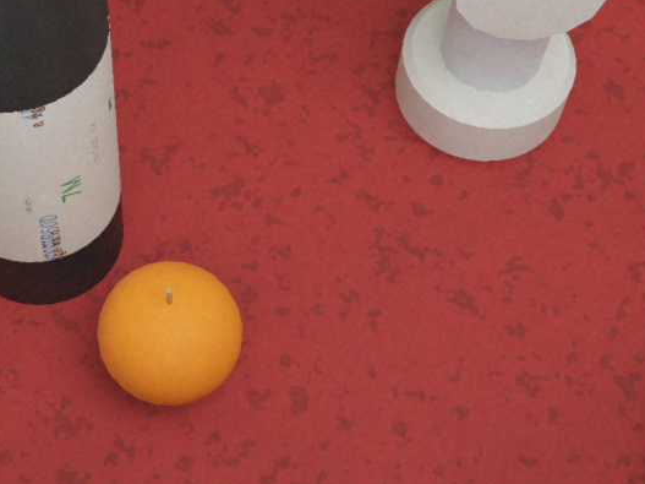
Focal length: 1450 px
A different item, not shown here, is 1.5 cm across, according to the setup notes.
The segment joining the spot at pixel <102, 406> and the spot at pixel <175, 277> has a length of 7.3 cm.
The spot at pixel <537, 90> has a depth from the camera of 69.1 cm.
